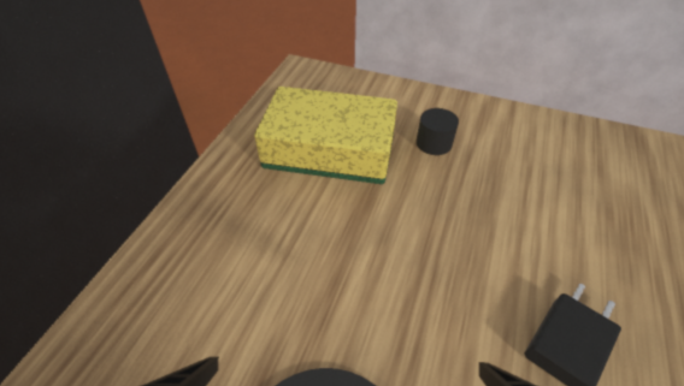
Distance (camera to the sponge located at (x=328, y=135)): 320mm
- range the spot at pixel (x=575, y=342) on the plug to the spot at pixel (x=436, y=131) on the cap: 188mm
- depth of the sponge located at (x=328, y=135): 320mm
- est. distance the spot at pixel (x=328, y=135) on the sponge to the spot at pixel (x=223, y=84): 1739mm
